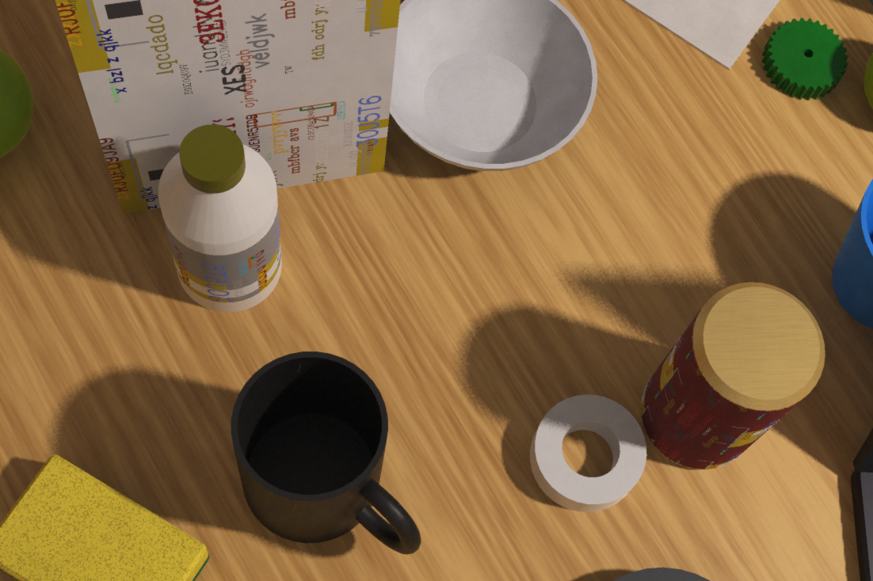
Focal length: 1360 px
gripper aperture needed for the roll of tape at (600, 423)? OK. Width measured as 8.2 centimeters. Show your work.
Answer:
Actual span = 8.2 cm (given)
So the width is 8.2 cm.
